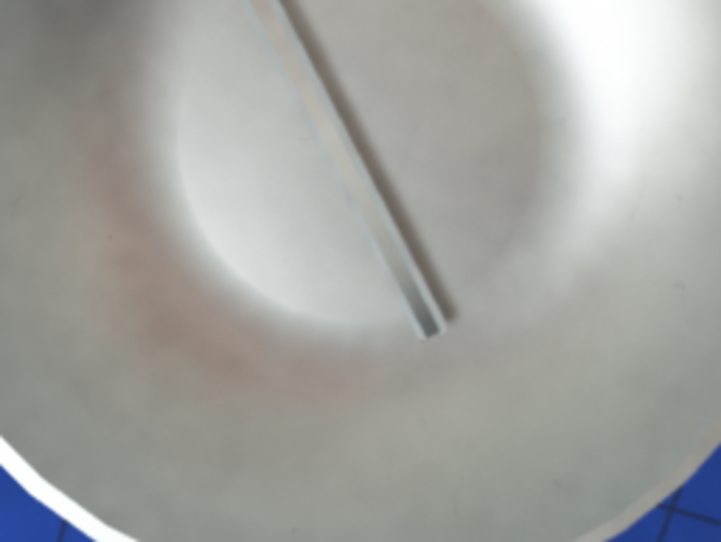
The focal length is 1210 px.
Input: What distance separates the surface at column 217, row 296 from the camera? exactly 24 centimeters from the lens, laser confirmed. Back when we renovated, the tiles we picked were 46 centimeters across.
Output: Using the given value, 24 centimeters.
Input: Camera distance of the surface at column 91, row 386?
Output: The camera is 23 centimeters from the surface at column 91, row 386.
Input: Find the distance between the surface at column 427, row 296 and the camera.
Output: The depth is 23 centimeters.
